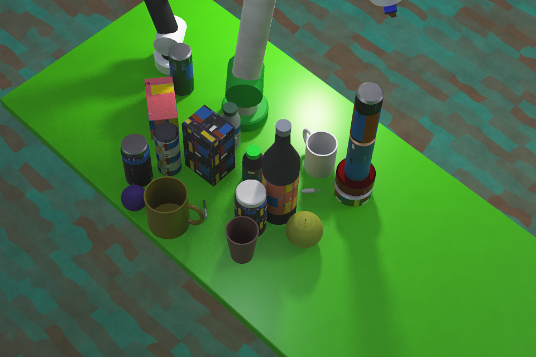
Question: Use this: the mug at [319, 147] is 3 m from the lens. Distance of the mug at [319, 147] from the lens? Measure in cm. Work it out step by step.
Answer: Depth = 300.0 cm (your figure)
Answer: 300.0 cm
